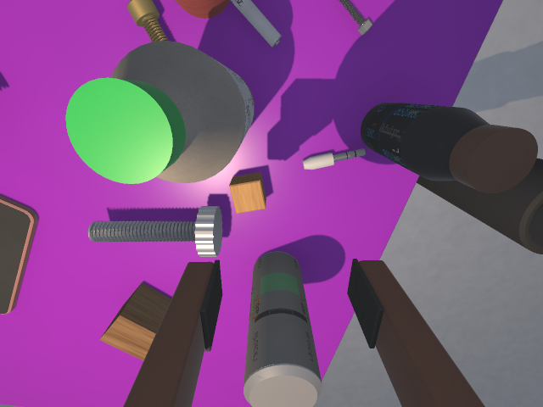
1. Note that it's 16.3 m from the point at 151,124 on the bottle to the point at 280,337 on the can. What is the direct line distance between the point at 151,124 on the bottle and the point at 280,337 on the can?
16.3 m can't be right. It looks like about 16.3 cm.
